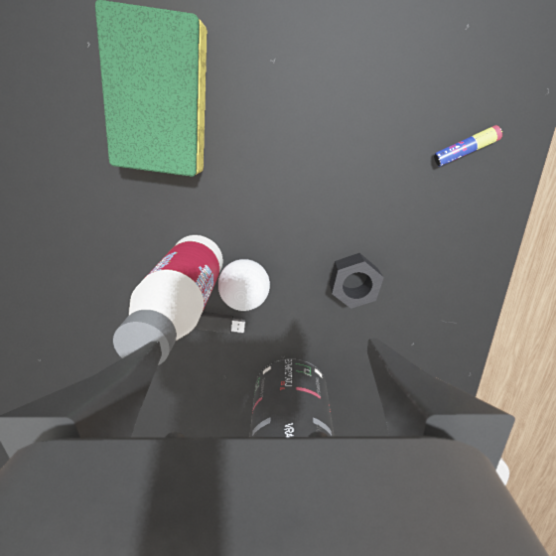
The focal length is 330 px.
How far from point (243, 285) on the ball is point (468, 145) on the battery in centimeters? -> 19.3 centimetres.
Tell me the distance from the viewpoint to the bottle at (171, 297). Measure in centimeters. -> 19.3 centimetres.
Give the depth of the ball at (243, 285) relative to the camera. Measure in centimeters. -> 25.3 centimetres.
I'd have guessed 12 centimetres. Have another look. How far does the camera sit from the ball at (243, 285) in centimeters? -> 25.3 centimetres.
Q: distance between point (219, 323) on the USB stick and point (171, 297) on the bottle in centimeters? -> 11.7 centimetres.
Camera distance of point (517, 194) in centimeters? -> 25.9 centimetres.
